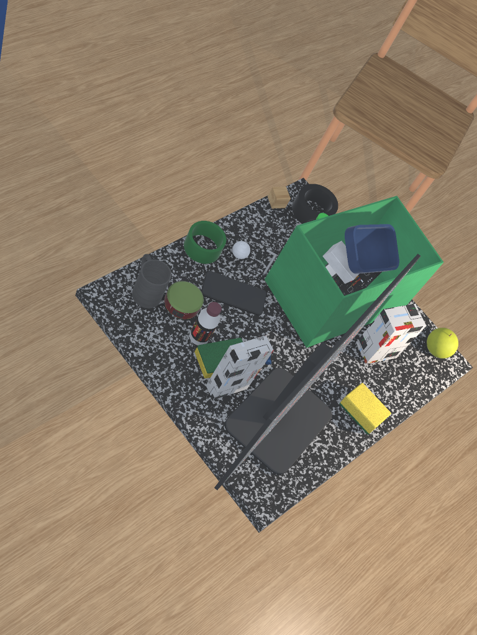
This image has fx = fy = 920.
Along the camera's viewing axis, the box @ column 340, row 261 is 2.07 metres out.
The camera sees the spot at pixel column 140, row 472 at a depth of 2.71 metres.
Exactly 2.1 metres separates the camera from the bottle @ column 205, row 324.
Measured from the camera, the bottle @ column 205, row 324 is 2.1 metres away.
